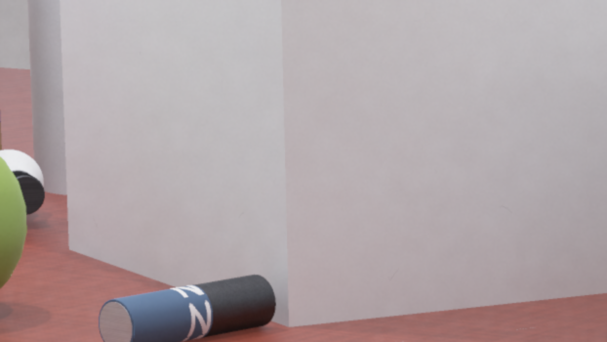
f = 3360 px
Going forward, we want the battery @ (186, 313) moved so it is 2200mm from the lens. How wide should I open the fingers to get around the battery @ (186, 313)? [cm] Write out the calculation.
Depth: about 113.4 cm
Endpoints: (182, 287), (192, 339)
Size in the image = sqrt((192 - 182)^2 + (339 - 287)^2) = 53 px
Real size = depth * size in the image / focal length = 113.4 * 53 / 3360 = 1.8 cm
